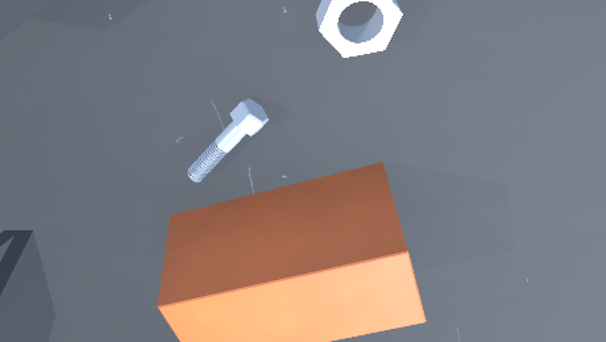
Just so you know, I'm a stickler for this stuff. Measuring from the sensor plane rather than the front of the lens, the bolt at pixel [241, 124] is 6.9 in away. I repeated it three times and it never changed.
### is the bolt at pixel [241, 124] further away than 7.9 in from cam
No

